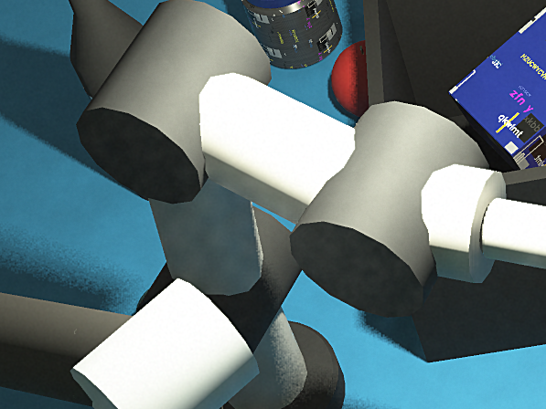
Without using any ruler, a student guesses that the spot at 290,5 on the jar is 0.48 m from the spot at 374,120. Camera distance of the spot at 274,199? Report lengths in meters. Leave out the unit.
1.26
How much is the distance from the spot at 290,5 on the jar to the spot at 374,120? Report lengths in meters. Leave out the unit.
0.61
